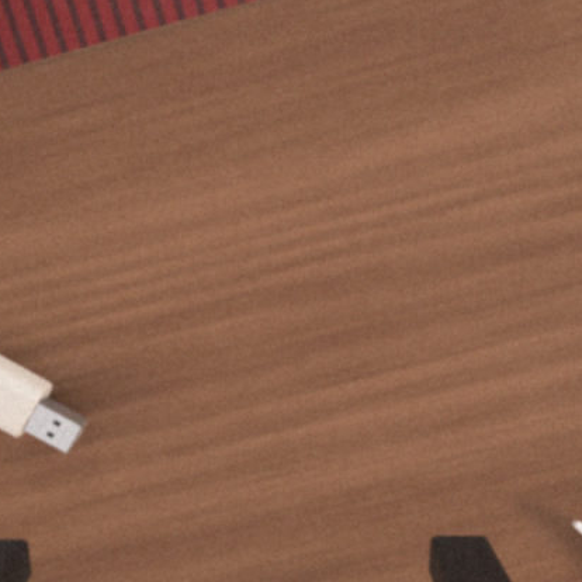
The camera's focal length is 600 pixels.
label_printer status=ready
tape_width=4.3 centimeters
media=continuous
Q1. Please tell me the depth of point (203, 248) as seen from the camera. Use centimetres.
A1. 14.7 centimeters.

